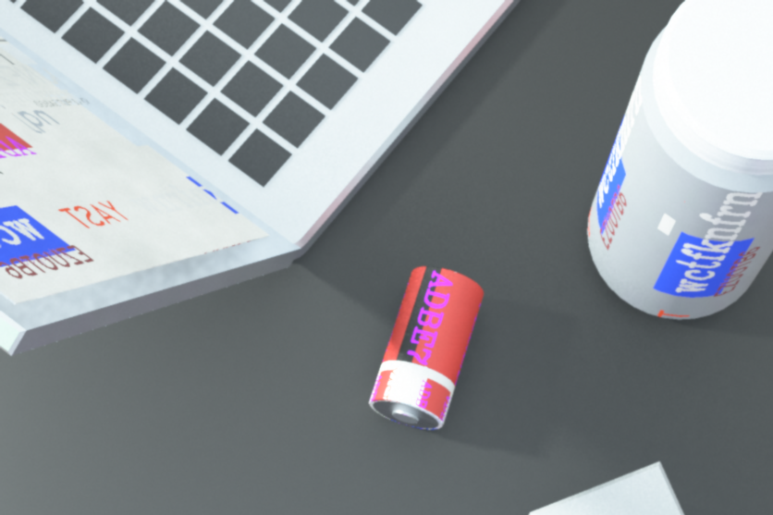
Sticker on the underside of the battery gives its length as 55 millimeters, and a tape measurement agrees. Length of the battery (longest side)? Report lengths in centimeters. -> 5.5 cm.
